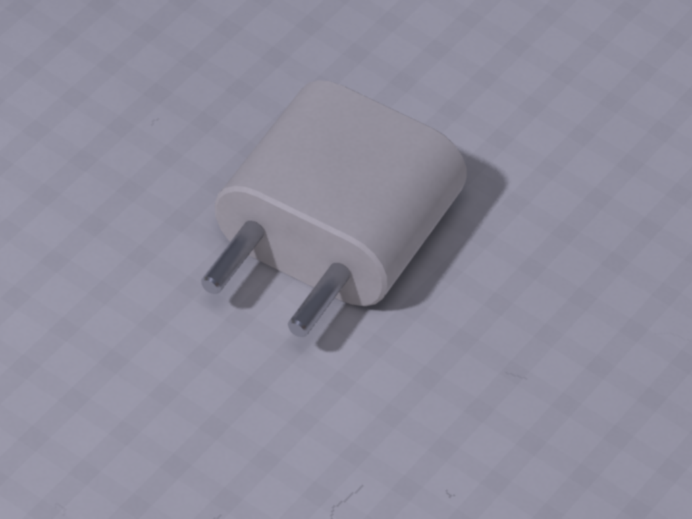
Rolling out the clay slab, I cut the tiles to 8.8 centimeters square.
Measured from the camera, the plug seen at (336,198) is 68.5 centimeters away.
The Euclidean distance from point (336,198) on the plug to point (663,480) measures 8.2 centimeters.
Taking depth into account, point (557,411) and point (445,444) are 2.4 centimeters apart.
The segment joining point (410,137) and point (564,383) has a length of 5.7 centimeters.
